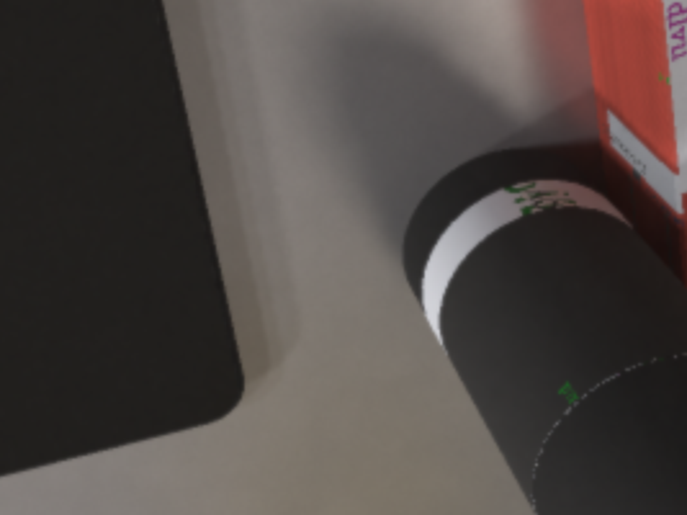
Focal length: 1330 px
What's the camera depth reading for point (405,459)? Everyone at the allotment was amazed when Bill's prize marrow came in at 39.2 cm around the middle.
About 34.1 cm.
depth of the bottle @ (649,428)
About 22.6 cm.
